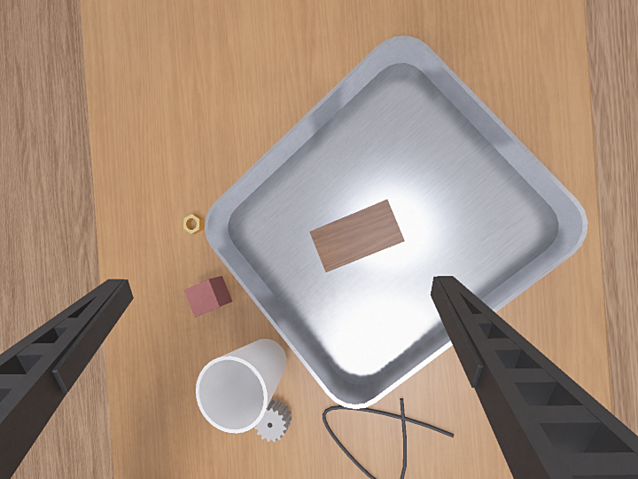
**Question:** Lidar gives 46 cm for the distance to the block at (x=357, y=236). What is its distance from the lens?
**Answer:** 46 cm

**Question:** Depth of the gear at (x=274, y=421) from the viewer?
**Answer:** 50.2 cm

